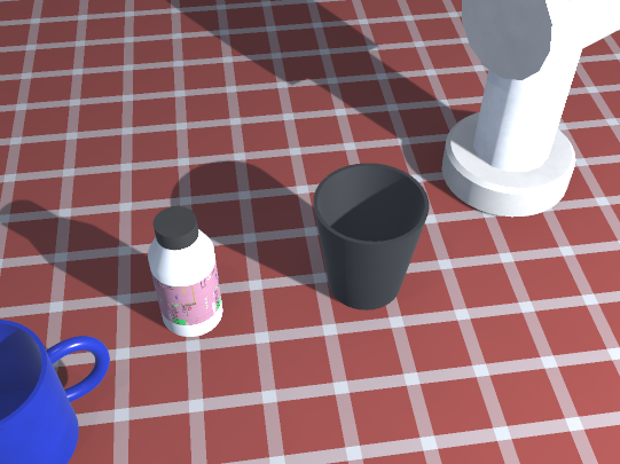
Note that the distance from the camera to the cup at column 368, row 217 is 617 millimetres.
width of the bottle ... 46 millimetres.
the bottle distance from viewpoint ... 537 millimetres.
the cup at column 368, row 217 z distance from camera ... 617 millimetres.
